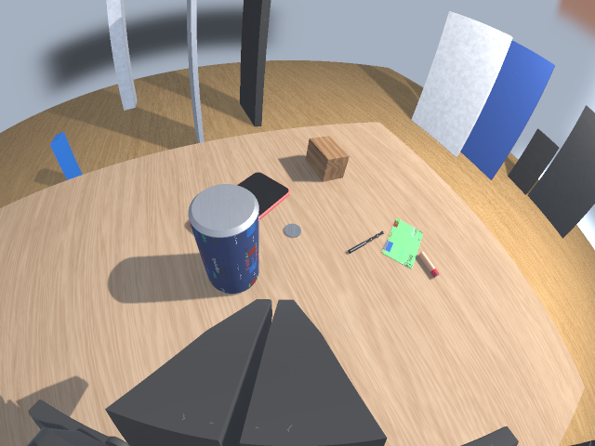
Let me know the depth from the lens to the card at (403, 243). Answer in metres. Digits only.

0.379

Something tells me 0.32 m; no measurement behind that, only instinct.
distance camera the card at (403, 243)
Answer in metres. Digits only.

0.379

